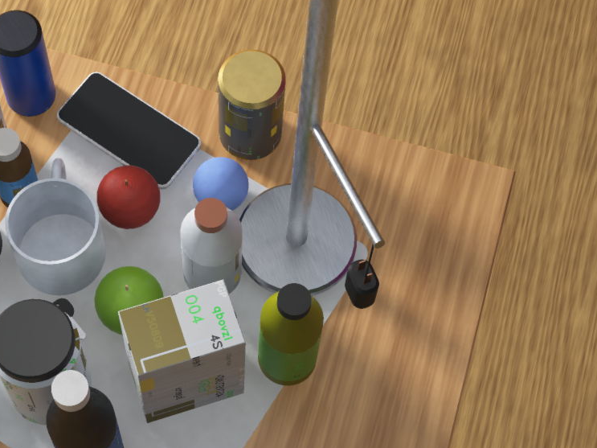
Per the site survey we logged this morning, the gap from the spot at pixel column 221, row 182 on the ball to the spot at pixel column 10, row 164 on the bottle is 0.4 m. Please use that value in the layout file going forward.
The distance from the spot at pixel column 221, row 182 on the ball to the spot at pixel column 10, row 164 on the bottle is 0.4 m.
